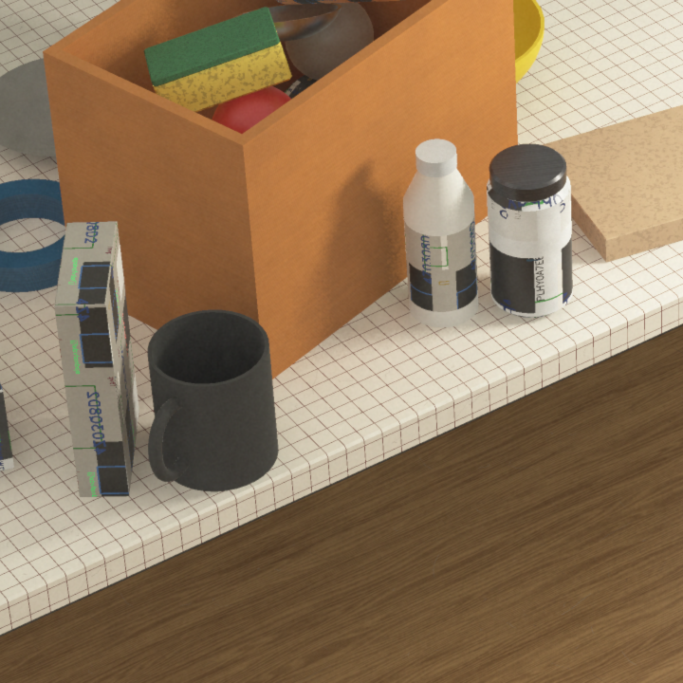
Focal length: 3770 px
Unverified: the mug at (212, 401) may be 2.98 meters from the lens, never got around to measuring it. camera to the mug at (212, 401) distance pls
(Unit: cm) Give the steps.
Actual size ≈ 13.1 cm
Endpoints: (212, 309), (213, 490)
Size in the image = √((213 − 212)² + (490 − 309)²) = 181 px
Distance = focal length × actual size / size in the image = 3770 × 13.1 / 181 = 272.9 cm
